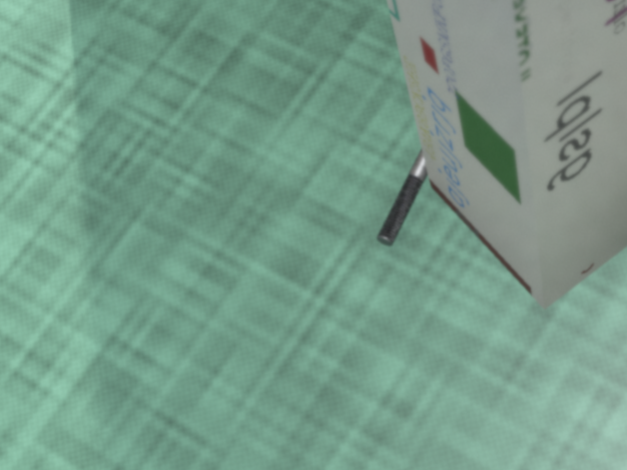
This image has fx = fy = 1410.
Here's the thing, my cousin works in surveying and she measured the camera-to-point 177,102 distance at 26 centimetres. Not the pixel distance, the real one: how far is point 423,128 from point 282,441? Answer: 5.5 centimetres
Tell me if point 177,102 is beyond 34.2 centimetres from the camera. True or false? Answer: false
